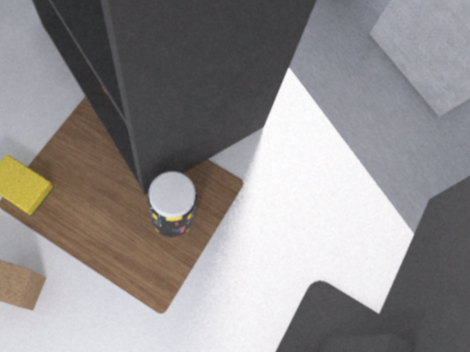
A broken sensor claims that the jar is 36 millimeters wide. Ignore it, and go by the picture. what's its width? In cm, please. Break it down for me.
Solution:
Distance from the camera ≈ 71.5 cm
Edges: (149, 204), (195, 204)
Span in pixels = 195 - 149 = 46 px
Focal length ≈ 490 px
Real span = distance from the camera * span in pixels / focal length = 71.5 * 46 / 490 = 6.7 cm
